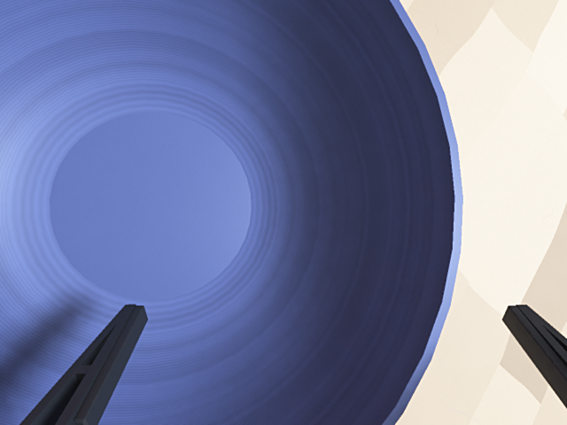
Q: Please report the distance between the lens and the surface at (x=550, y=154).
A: 7.6 in
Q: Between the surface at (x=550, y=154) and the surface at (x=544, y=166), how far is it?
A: 0.4 in
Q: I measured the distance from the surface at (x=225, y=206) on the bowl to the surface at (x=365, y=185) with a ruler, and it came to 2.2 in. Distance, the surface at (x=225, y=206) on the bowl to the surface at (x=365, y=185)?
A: 2.2 in
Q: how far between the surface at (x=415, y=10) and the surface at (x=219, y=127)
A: 4.9 in
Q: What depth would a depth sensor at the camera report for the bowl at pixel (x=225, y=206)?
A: 5.3 in
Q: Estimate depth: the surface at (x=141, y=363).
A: 4.5 in
